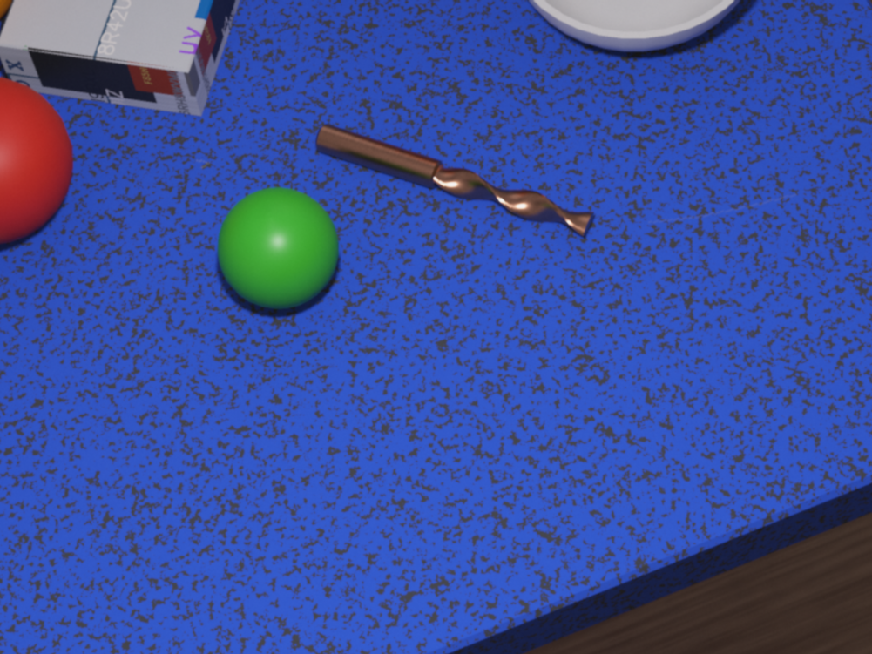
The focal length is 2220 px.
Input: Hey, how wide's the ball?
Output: 4.2 centimeters
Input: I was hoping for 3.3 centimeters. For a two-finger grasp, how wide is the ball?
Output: 4.2 centimeters
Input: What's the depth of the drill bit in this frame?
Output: 81.1 centimeters
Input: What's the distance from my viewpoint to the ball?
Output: 76.3 centimeters
